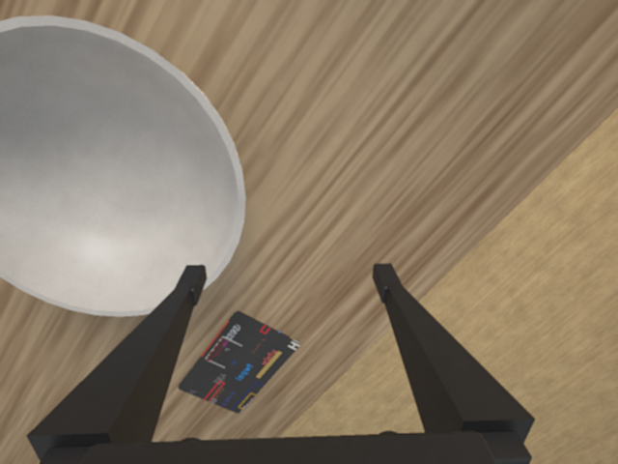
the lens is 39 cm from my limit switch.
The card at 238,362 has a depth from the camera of 25 cm.
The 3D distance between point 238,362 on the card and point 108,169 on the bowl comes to 15.5 cm.
